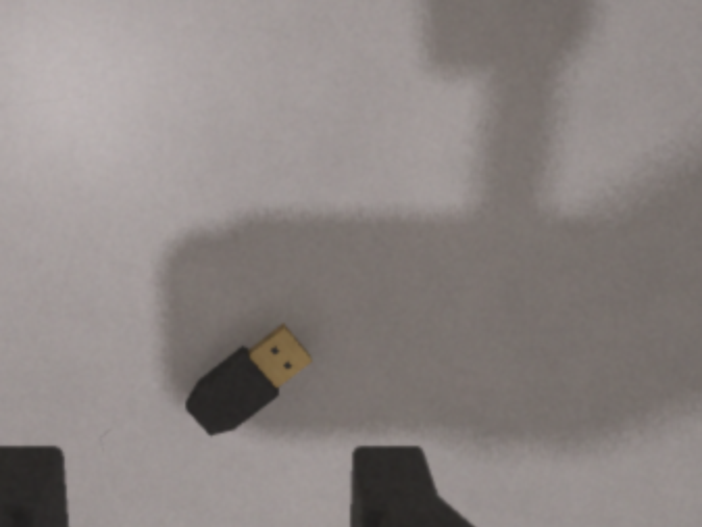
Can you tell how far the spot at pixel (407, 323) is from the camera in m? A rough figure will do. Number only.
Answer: 0.22
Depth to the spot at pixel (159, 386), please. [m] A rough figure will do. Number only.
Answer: 0.22
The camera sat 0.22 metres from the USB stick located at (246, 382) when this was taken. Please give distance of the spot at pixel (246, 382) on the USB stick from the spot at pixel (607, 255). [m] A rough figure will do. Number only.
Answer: 0.11
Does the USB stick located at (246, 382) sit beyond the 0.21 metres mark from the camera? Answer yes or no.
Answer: yes
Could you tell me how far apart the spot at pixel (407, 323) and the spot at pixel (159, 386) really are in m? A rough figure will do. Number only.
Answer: 0.07
